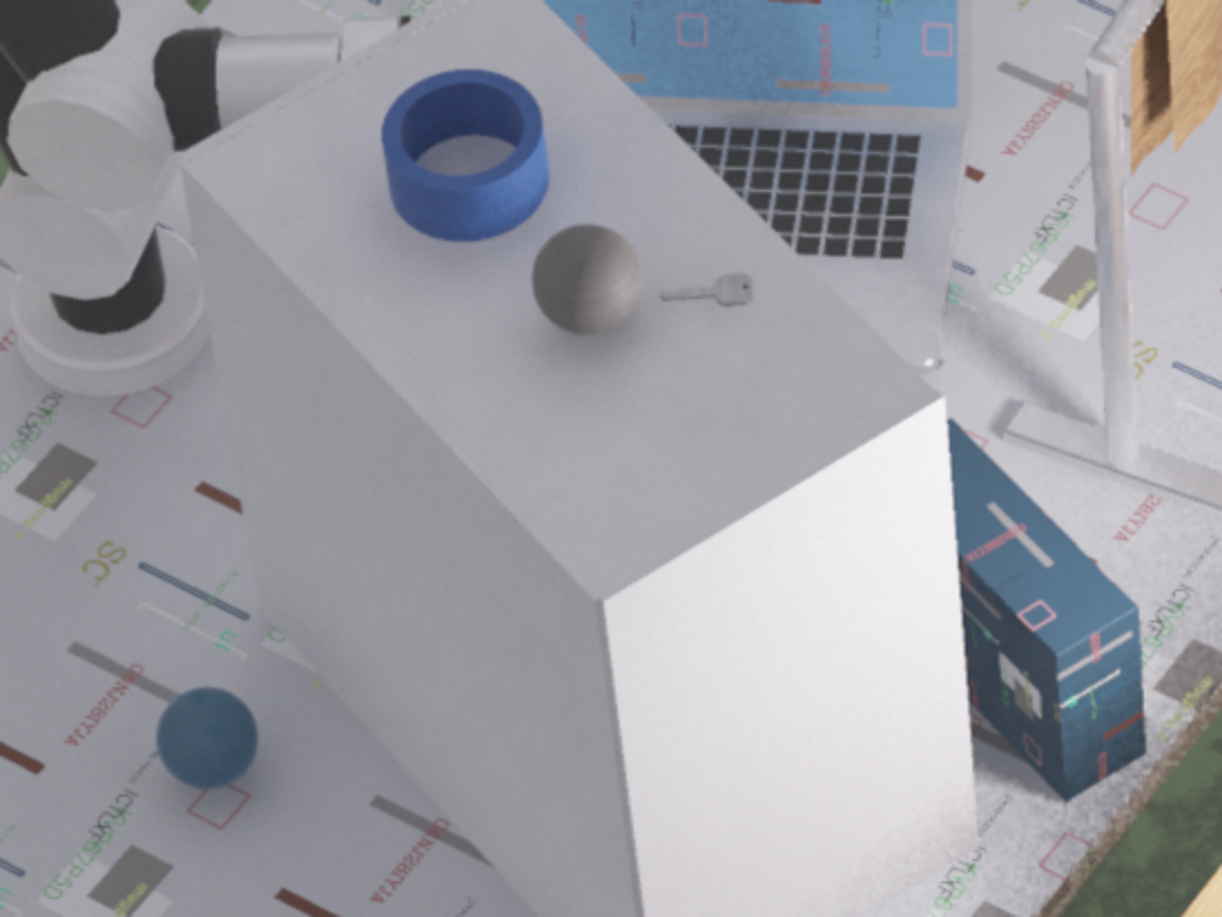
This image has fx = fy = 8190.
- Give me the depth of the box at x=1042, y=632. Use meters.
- It's roughly 5.11 m from the lens.
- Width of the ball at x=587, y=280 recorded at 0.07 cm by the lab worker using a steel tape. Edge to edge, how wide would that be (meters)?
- About 0.07 m, going by the photo. Is 0.07 cm a typo?
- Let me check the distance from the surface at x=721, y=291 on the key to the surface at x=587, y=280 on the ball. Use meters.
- Straight line: 0.1 m.
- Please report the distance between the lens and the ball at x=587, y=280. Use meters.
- It's roughly 4.87 m from the lens.
